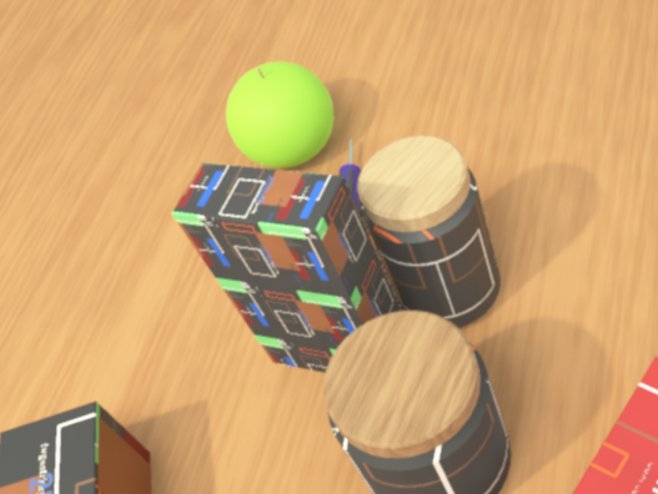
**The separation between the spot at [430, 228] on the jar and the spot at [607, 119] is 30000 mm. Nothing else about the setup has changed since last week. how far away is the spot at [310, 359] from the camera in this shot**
585 mm

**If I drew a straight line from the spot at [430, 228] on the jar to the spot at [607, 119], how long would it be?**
About 230 mm, going by the photo. Is 30000 mm a typo?

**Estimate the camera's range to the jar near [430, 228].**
508 mm

